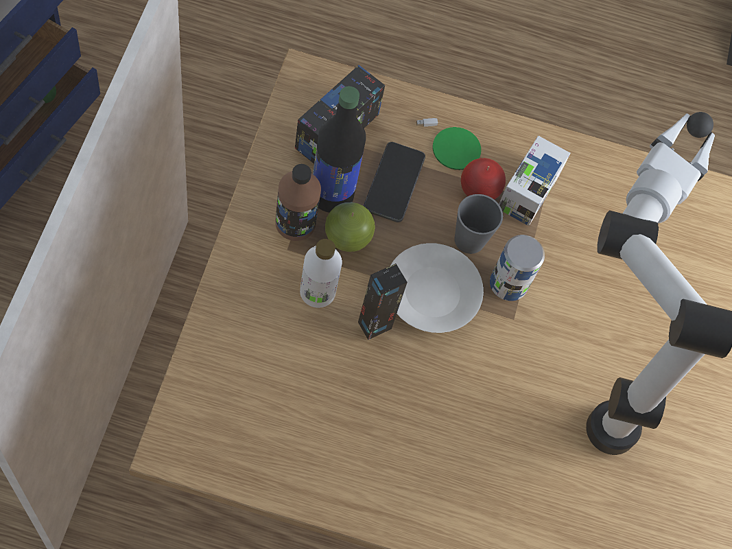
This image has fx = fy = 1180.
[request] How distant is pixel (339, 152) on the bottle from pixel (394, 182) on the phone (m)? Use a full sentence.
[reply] Going straight from pixel (394, 182) on the phone to pixel (339, 152) on the bottle covers 0.22 m.
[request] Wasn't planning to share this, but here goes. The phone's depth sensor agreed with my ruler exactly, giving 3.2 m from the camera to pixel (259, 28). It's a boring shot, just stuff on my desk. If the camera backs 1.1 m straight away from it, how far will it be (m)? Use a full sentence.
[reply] Going by the figure you gave, it's 4.3 m.
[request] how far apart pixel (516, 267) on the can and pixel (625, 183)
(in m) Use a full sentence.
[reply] Measured point to point, pixel (516, 267) on the can and pixel (625, 183) are 0.36 m apart.
